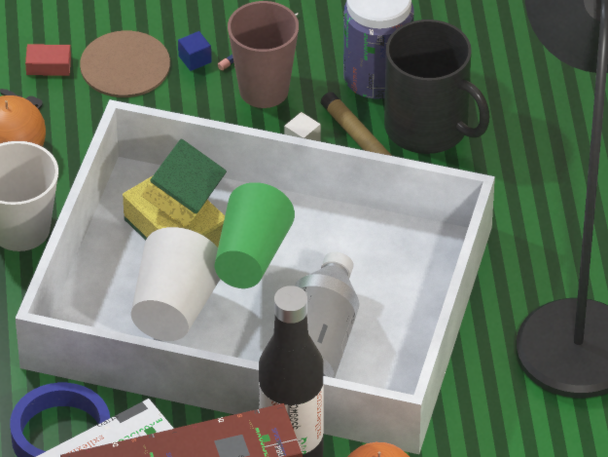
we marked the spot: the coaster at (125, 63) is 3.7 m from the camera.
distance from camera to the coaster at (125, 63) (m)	3.7
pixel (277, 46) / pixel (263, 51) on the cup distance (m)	0.08
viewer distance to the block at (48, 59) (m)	3.68
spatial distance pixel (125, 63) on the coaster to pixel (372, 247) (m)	0.36
